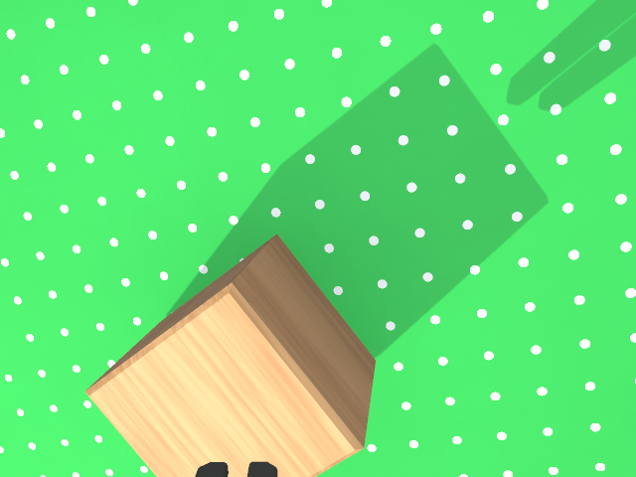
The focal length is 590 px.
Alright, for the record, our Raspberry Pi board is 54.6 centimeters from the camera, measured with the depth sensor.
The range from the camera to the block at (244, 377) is 12.4 centimeters.
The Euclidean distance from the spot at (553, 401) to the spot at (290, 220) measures 8.7 centimeters.
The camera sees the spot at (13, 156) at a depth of 16.9 centimeters.
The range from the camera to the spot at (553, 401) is 16.2 centimeters.
